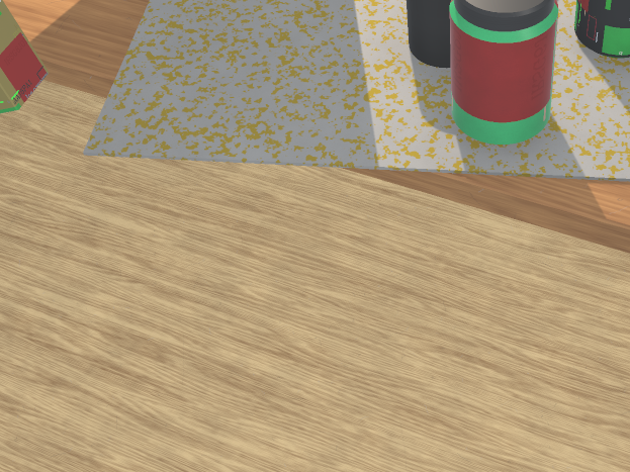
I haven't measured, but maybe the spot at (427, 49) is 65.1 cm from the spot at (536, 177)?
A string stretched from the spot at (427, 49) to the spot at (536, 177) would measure 13.6 cm.
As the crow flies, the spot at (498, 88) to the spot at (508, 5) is 6 cm.
